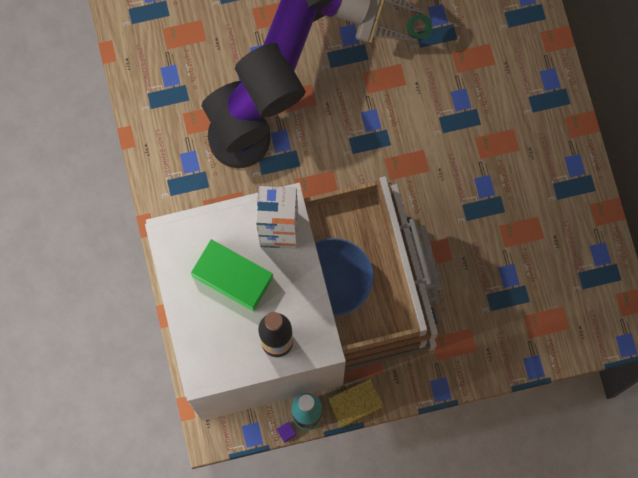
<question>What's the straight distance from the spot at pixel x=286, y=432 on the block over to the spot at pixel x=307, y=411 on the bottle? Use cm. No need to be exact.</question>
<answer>19</answer>
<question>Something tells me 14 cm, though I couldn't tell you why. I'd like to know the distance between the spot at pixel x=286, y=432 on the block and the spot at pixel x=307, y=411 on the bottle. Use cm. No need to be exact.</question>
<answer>19</answer>
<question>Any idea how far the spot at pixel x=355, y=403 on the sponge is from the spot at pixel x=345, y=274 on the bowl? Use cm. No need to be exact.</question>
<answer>32</answer>
